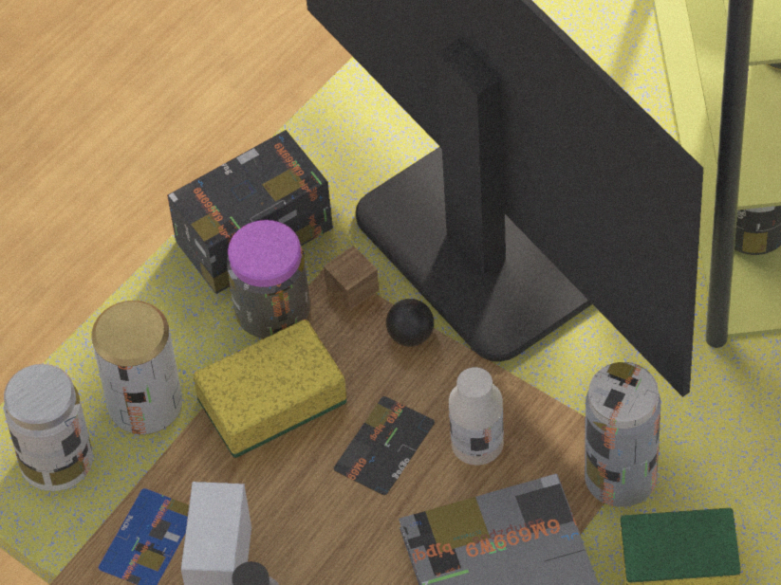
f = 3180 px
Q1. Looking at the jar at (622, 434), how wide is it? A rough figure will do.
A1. 6 centimetres

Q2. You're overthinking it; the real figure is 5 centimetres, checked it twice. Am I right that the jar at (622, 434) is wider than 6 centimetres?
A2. nope

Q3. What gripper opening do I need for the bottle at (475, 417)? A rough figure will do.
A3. 4 centimetres

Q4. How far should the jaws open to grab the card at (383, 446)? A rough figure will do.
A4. 4 centimetres

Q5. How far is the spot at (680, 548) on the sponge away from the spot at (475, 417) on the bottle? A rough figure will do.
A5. 17 centimetres

